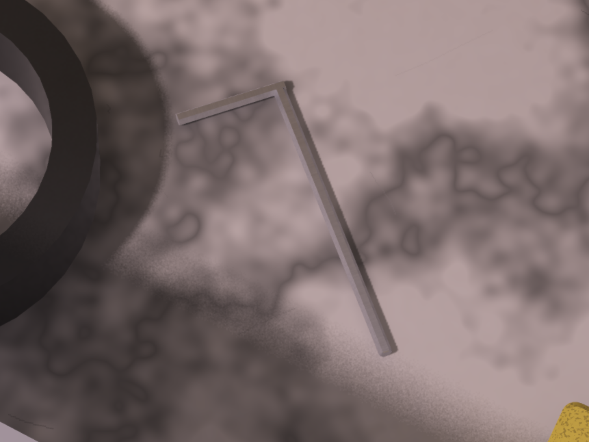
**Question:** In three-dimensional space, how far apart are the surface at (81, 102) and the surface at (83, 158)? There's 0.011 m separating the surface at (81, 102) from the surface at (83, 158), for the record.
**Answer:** 0.011 m.

